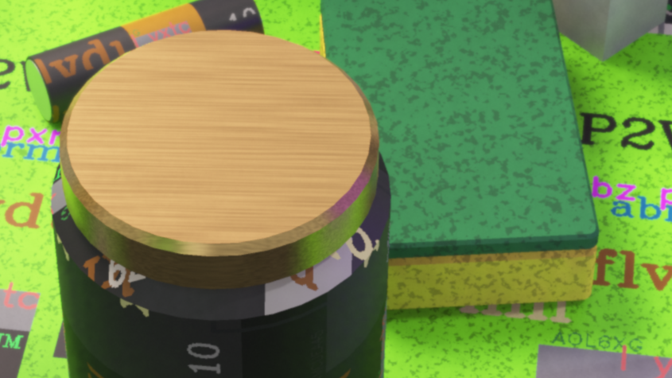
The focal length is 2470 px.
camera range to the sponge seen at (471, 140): 0.692 meters.
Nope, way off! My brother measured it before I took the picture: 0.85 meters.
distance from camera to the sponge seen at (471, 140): 0.85 meters.
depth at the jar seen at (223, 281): 0.685 meters.
